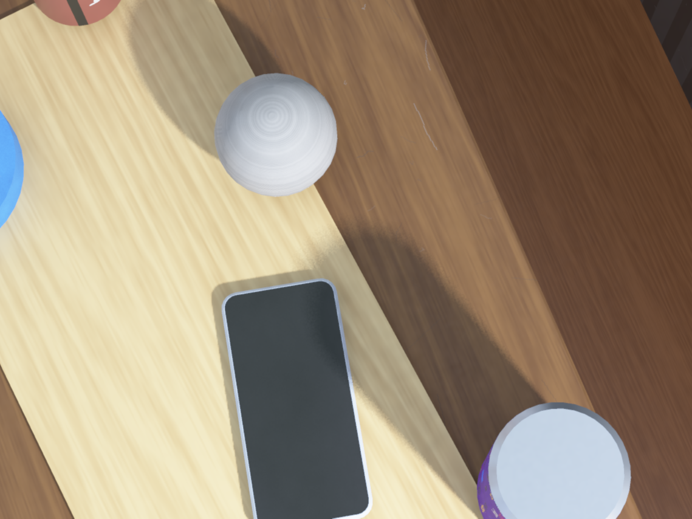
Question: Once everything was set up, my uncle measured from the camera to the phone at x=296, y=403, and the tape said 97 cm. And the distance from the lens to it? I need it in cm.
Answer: 97 cm

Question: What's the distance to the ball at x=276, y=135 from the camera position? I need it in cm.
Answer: 94 cm

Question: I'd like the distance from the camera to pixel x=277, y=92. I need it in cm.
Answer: 95 cm

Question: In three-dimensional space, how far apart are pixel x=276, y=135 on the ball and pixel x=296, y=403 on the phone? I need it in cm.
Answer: 16 cm

